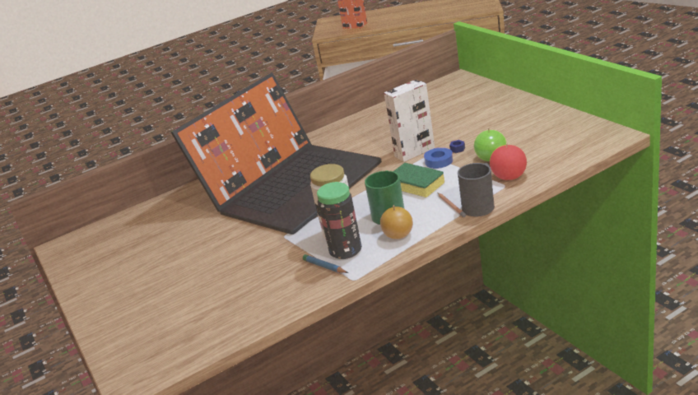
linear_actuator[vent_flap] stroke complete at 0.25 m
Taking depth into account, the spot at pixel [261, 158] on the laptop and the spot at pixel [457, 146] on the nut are 0.5 m apart.
